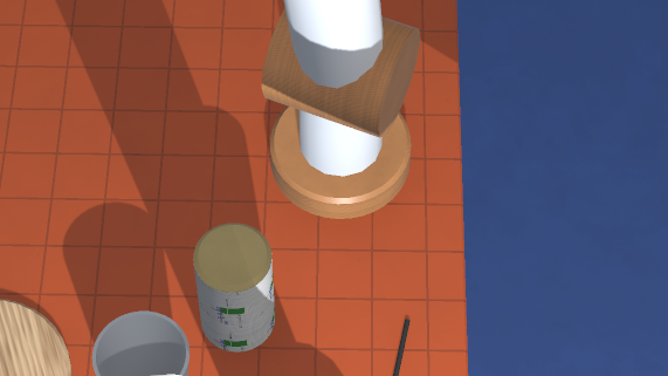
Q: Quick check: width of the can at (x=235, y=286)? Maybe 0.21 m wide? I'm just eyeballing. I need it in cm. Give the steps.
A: Distance: about 149.3 cm
Edge pixels: (198, 292), (272, 282)
Span in pixels = sqrt((272 - 198)^2 + (292 - 282)^2) = 75 px
Focal length: about 1770 px
Actual span = distance * span in pixels / focal length = 149.3 * 75 / 1770 = 6.3 cm
